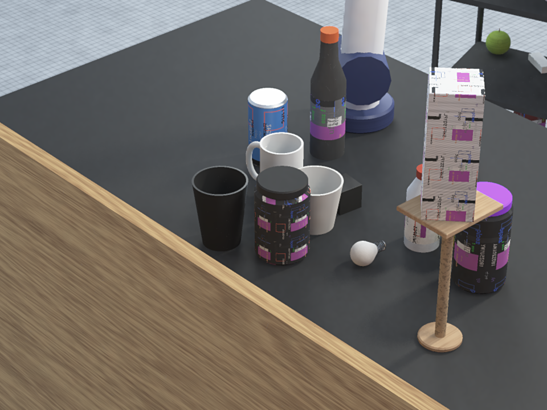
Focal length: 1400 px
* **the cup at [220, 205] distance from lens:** 2.1 meters.
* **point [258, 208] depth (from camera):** 2.1 meters.
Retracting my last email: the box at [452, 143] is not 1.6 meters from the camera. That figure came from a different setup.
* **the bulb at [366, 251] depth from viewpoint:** 2.1 meters.
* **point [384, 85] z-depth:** 2.4 meters.
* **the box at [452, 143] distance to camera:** 1.8 meters.
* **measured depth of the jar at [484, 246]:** 2 meters.
